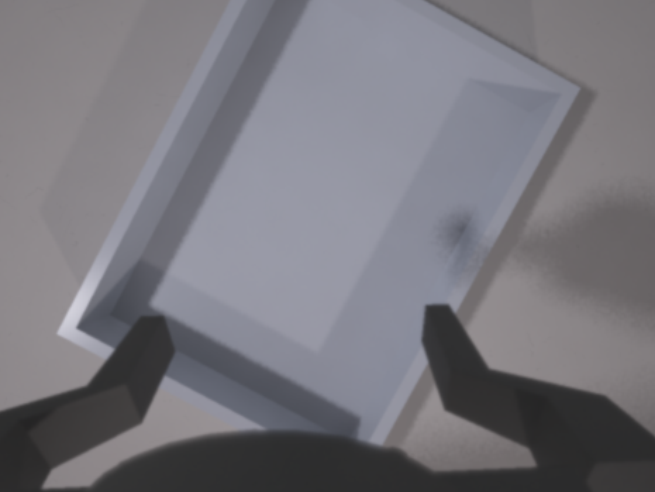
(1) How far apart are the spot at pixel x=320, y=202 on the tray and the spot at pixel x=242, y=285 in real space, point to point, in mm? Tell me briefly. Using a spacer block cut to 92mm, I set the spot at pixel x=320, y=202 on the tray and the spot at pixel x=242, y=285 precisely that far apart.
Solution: 92mm, as you mentioned.
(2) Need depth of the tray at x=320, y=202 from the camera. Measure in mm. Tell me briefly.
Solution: That's 299mm.
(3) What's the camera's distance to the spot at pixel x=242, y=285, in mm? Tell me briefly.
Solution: That's 301mm.
